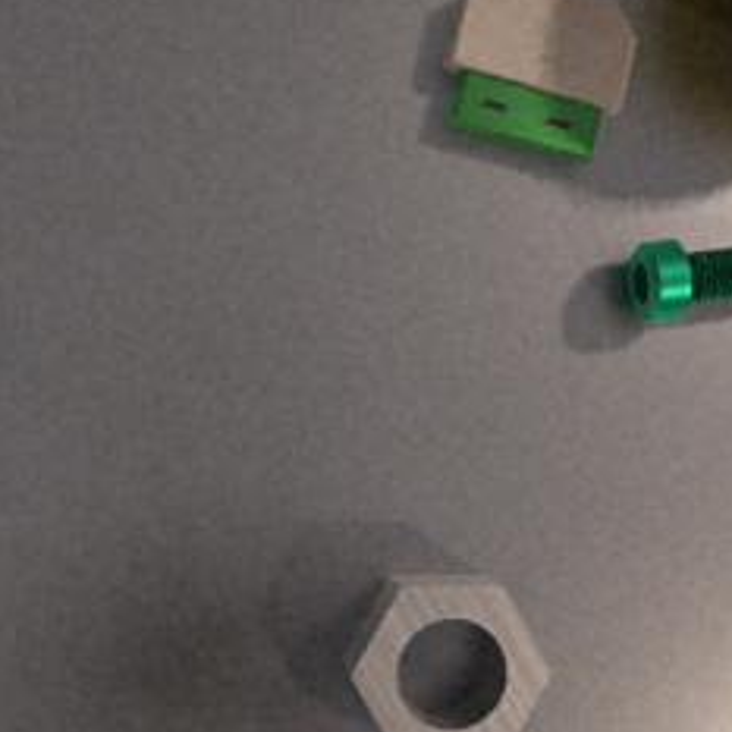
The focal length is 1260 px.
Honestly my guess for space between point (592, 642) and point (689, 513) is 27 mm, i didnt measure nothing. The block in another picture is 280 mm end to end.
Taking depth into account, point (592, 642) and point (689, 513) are 32 mm apart.
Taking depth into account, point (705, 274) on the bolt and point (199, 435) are 100 mm apart.
